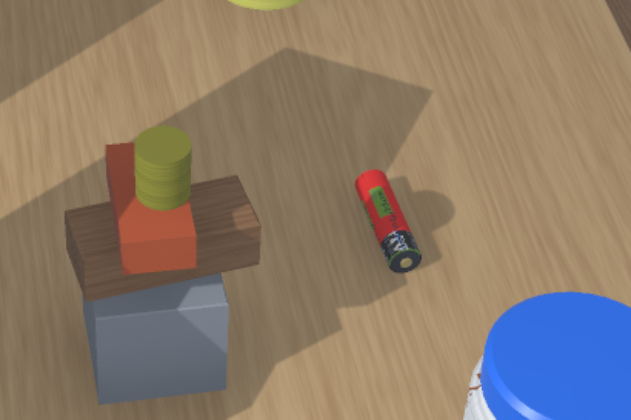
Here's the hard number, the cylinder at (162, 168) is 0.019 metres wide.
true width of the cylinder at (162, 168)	0.019 metres
